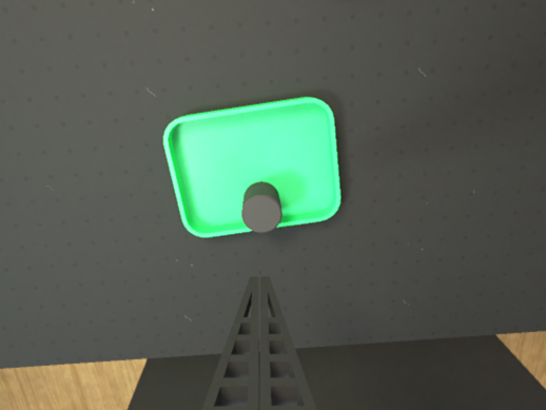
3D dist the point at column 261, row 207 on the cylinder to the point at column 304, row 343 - 145mm
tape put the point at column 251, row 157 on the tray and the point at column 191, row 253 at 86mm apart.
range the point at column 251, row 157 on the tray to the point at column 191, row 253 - 86mm
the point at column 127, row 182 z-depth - 235mm
